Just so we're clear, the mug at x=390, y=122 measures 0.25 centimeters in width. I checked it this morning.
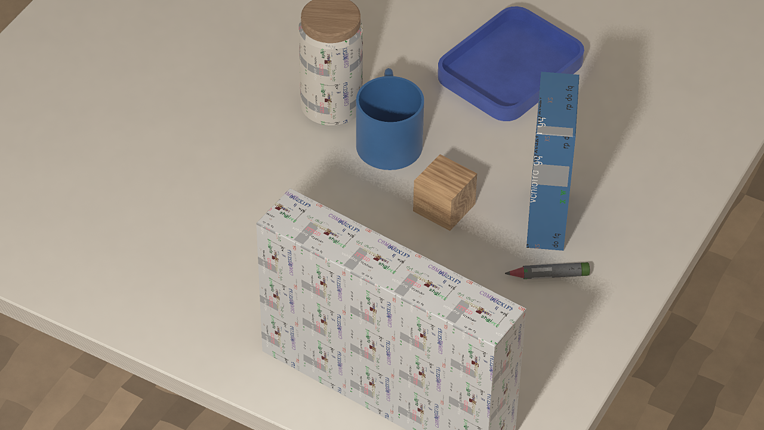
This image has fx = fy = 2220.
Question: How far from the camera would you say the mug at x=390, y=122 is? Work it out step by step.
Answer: 0.25 centimeters can't be right, so I'll go by the picture.
True span ≈ 7.7 cm
Edge pixels: (356, 118), (423, 119)
Span in the image = √((423 − 356)² + (119 − 118)²) = 67 px
Depth = focal length × true span ÷ span in the image = 2220 × 7.7 ÷ 67 = 255.1 cm
